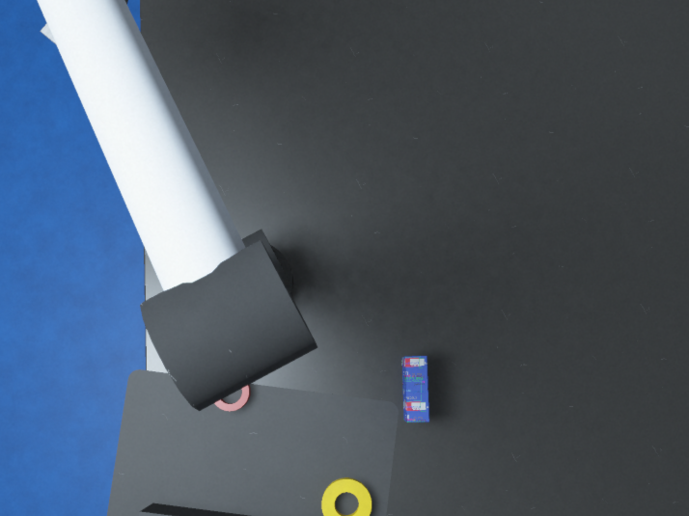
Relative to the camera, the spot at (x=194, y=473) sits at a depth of 114.9 cm.
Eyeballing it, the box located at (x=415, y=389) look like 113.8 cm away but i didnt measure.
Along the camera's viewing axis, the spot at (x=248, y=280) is 55.1 cm out.
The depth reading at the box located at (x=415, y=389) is 109.4 cm.
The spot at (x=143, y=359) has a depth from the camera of 201.2 cm.
